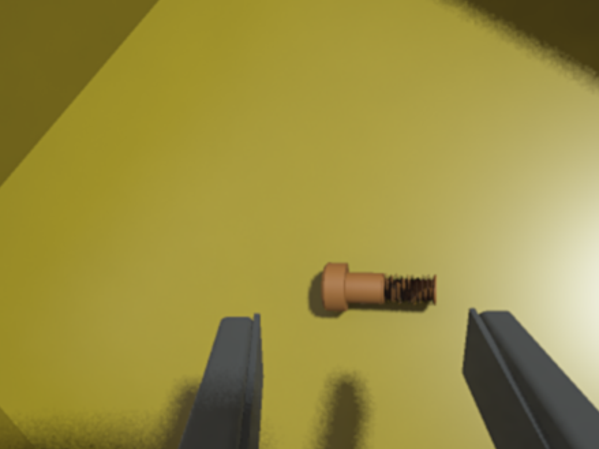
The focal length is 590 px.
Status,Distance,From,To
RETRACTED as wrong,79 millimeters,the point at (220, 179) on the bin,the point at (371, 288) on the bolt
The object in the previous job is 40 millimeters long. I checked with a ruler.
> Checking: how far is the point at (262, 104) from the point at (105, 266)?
66 millimeters
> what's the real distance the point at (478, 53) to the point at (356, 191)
50 millimeters
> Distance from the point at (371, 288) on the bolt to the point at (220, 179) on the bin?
56 millimeters
